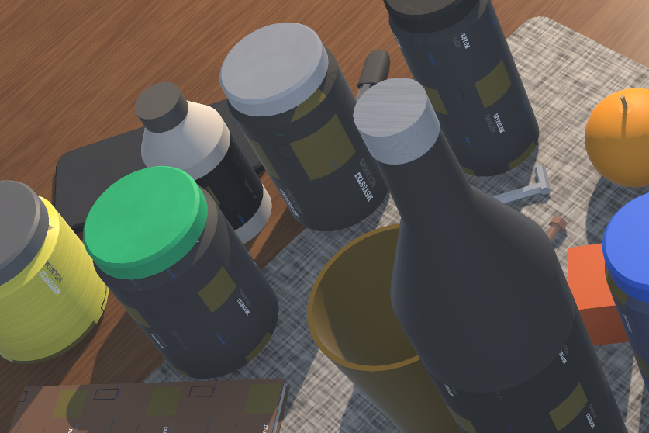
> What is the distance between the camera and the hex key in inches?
36 inches
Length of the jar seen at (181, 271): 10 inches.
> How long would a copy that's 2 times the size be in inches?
20 inches
